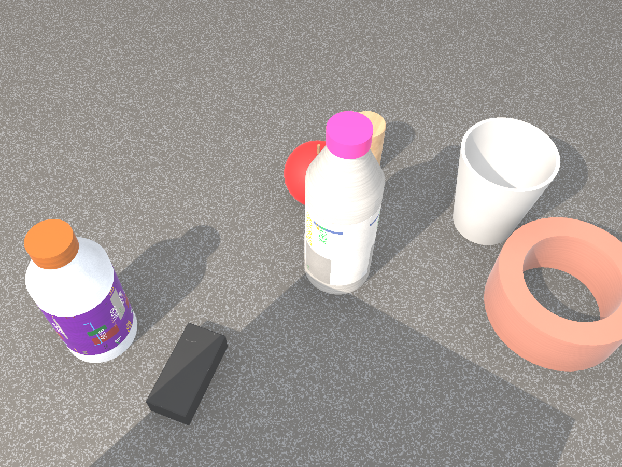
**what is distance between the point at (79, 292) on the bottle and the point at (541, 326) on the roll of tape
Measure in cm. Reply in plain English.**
It comes to 32.3 cm.

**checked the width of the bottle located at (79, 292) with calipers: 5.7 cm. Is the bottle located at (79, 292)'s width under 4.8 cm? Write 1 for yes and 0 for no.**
0

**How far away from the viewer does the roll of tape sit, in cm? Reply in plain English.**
The camera is 48.1 cm from the roll of tape.

